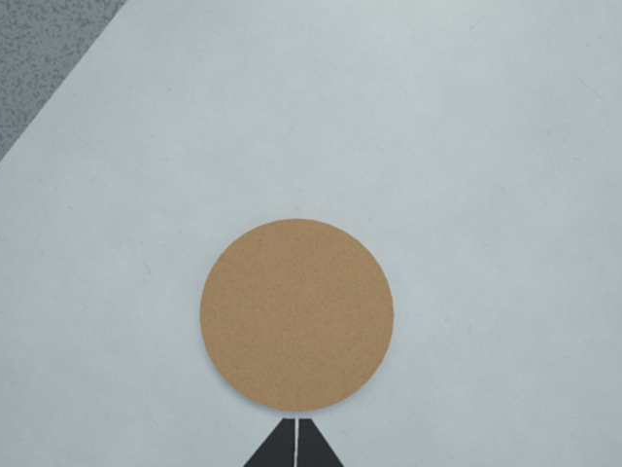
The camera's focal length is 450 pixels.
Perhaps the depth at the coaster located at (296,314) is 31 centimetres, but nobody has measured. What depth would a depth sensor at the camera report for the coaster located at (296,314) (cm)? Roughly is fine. The coaster located at (296,314) sits about 23 centimetres away.
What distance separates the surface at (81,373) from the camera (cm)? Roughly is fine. It's 24 centimetres away.
